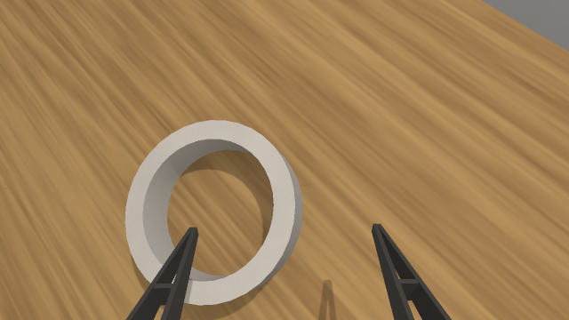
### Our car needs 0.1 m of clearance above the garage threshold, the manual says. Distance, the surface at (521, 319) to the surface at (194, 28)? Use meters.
0.258

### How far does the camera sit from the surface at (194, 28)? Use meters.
0.231

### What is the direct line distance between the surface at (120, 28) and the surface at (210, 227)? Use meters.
0.173

